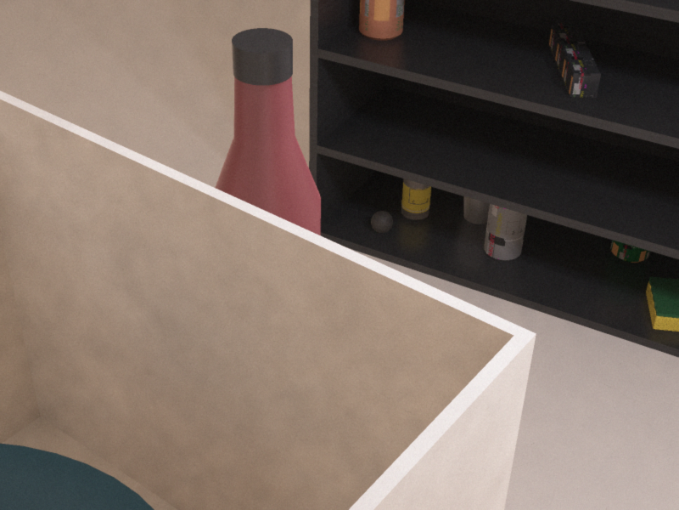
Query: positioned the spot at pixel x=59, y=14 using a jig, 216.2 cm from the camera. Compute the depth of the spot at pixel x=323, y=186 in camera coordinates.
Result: 146.7 cm
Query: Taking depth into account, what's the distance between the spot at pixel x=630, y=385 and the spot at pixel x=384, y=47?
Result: 54.3 cm
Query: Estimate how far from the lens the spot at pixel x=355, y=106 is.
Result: 148.2 cm
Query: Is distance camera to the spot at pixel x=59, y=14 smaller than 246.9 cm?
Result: yes
